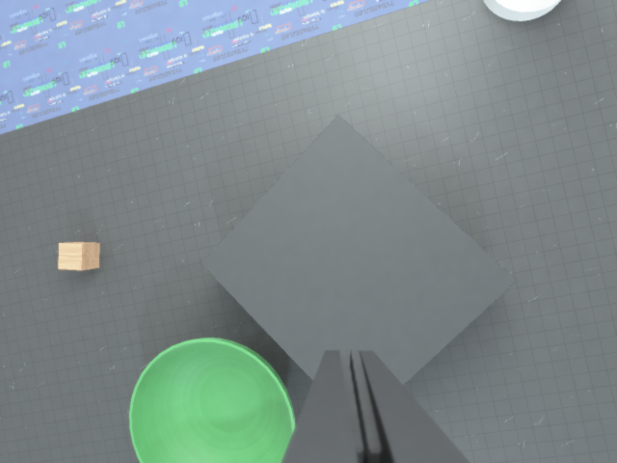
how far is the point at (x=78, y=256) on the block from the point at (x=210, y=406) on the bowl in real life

Approx. 0.25 m.

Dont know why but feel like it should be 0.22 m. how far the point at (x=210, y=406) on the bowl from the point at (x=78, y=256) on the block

Approx. 0.25 m.

